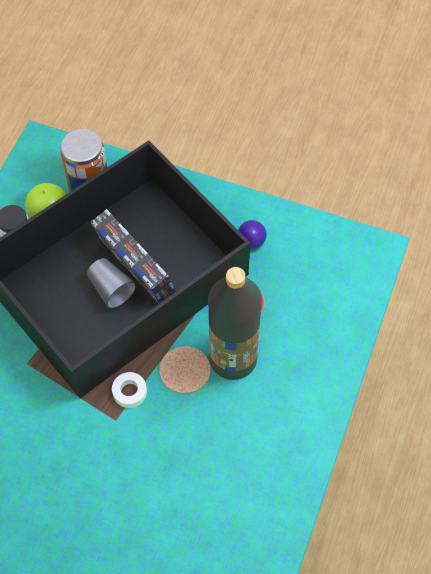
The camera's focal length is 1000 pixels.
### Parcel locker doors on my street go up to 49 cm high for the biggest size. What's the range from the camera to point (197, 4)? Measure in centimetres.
342 cm.

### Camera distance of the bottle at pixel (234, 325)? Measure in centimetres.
162 cm.

